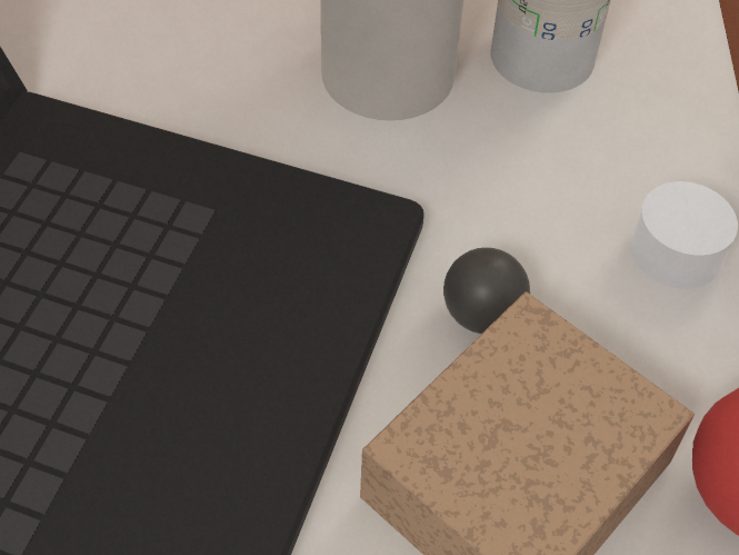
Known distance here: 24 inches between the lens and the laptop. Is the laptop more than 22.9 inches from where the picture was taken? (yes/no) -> yes
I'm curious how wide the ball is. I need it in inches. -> 1.7 inches
